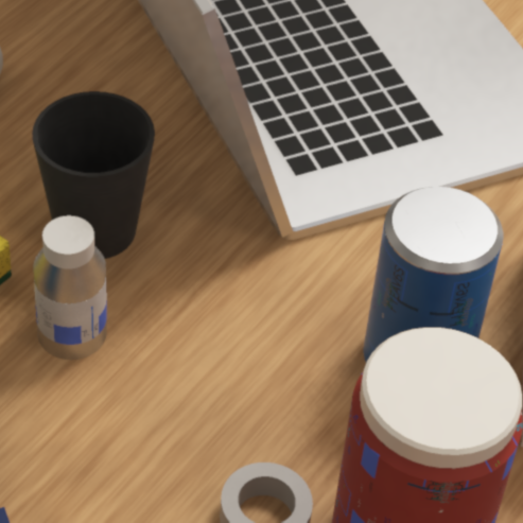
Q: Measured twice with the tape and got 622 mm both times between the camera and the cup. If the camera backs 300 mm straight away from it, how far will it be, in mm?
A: That comes to 922 mm.
